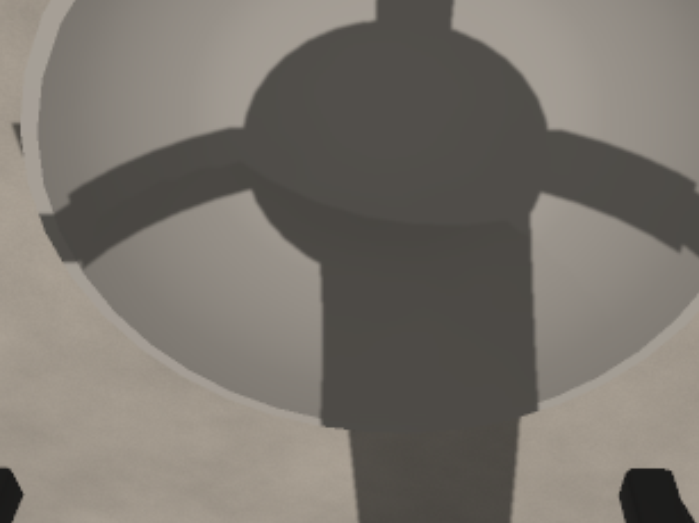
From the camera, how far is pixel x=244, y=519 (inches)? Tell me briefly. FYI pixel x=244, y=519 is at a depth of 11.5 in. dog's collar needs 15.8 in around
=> Pixel x=244, y=519 is at a depth of 11.5 in.
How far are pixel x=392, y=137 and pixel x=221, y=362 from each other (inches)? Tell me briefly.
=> Taking depth into account, pixel x=392, y=137 and pixel x=221, y=362 are 2.7 in apart.
